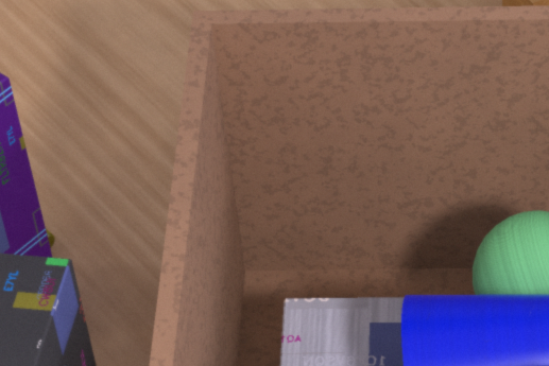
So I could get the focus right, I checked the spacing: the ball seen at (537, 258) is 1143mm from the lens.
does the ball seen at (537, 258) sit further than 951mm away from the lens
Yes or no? Yes.
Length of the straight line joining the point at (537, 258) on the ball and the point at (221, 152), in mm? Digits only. 221
